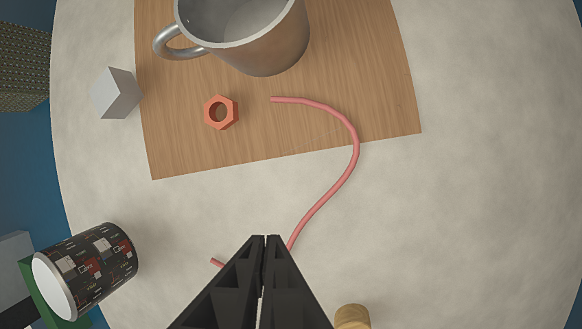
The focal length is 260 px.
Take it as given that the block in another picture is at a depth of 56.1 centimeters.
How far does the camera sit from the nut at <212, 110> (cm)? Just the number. 20.9
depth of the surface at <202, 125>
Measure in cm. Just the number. 22
